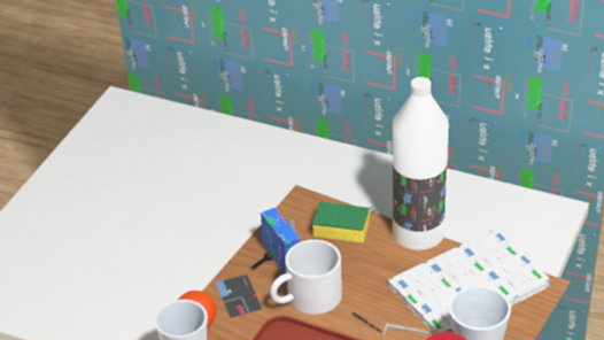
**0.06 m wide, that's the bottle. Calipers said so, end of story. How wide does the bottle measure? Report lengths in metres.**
The stated value is 0.06 m.

